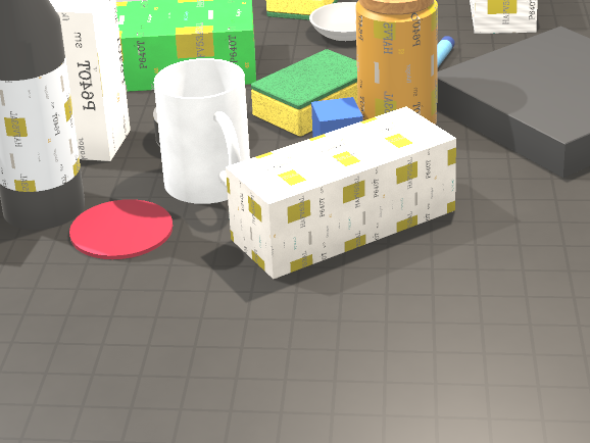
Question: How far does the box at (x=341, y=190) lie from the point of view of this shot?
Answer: 110.2 cm.

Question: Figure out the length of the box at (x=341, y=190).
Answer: 20.4 cm.

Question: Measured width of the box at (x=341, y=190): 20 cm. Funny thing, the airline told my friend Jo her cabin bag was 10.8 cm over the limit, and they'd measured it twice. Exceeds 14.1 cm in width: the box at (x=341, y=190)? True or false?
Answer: True.

